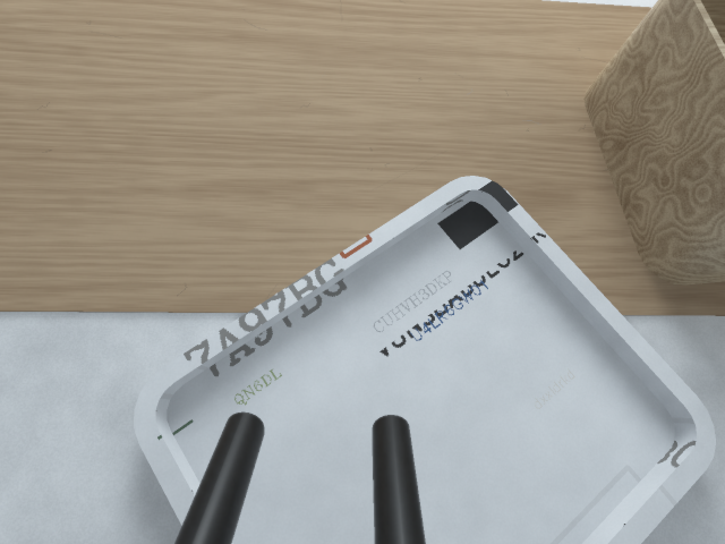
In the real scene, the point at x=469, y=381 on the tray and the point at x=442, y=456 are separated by 32 millimeters, point to point.
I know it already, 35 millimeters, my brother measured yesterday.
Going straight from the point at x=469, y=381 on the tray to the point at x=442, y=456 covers 35 millimeters.
